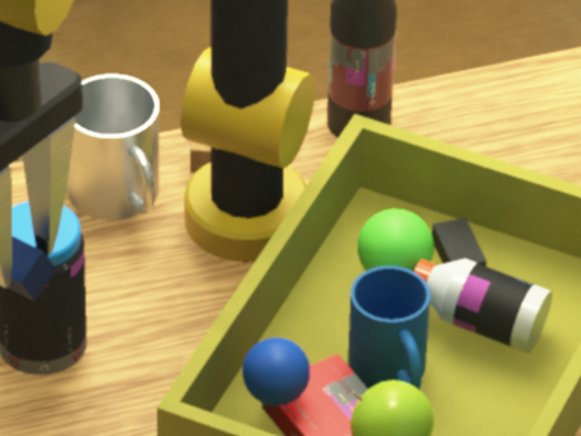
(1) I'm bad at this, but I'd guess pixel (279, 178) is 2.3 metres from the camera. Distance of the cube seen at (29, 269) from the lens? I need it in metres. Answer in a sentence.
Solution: The distance from the camera to the cube seen at (29, 269) is 2.65 metres.
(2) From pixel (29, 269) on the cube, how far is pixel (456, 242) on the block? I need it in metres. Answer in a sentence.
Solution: Taking depth into account, pixel (29, 269) on the cube and pixel (456, 242) on the block are 0.61 metres apart.
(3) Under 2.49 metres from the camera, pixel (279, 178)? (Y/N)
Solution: N
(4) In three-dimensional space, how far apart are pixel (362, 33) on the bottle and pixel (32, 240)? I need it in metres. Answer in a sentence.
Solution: The direct distance between pixel (362, 33) on the bottle and pixel (32, 240) works out to 0.4 metres.
